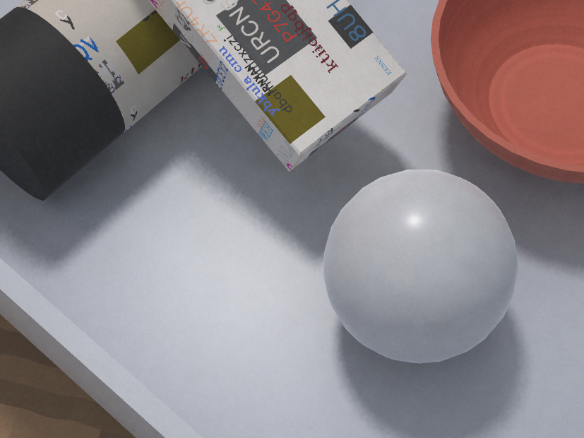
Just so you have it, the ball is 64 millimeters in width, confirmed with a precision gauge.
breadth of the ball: 64 millimeters
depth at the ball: 286 millimeters
